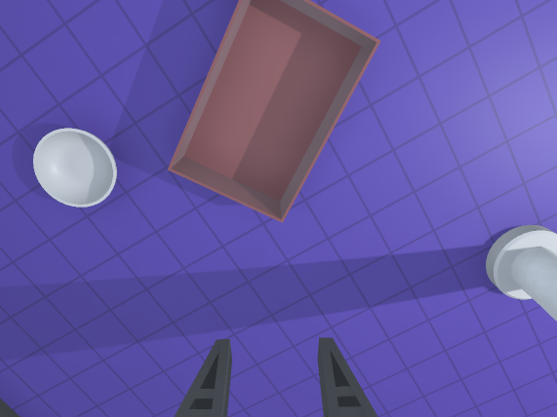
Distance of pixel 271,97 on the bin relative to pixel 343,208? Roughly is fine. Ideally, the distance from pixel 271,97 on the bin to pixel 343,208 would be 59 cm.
About 15 cm
